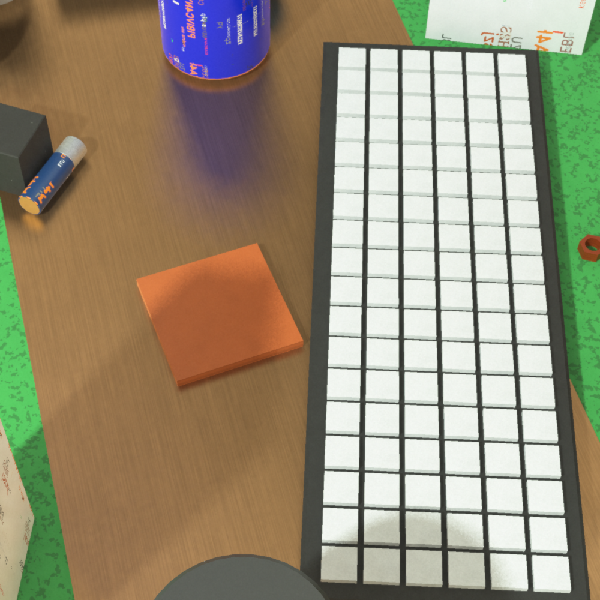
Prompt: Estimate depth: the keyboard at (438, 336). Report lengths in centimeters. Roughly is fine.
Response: about 65 cm

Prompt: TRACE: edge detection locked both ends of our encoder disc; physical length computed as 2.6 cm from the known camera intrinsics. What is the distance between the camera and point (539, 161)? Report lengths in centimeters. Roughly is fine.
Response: about 72 cm

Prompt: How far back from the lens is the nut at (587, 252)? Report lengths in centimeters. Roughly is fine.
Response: about 69 cm

